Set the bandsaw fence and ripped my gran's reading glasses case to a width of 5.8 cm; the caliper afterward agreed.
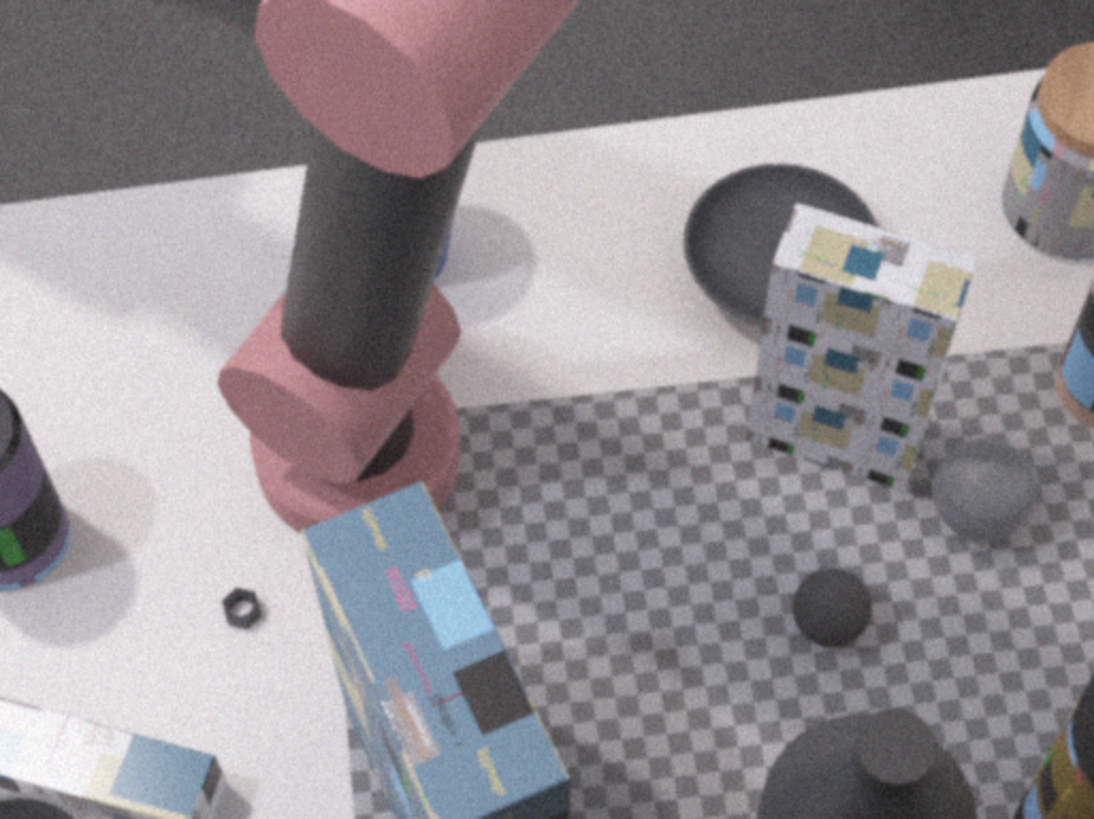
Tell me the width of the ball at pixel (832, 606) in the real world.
4 cm.
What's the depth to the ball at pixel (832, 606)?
109.4 cm.
